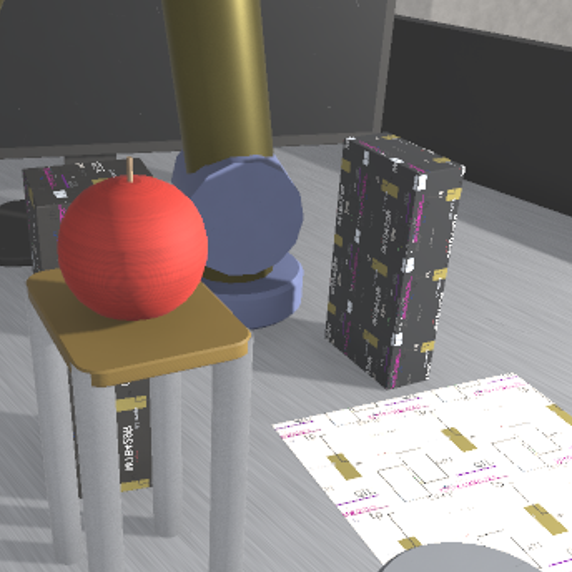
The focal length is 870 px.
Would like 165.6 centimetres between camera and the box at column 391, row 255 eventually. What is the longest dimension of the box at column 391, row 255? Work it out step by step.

Distance ≈ 65.8 cm
Edges: (368, 373), (406, 142)
Span in pixels = √((406 − 368)² + (373 − 142)²) = 234 px
True span = distance × span in pixels / focal length = 65.8 × 234 / 870 = 17.7 cm
